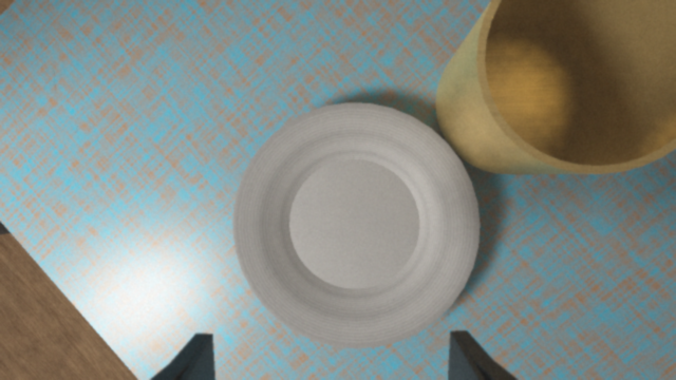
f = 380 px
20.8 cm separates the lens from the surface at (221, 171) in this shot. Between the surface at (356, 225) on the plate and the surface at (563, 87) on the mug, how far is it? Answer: around 12.4 cm
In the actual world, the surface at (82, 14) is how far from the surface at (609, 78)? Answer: around 27 cm
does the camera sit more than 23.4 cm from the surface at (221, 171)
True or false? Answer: false
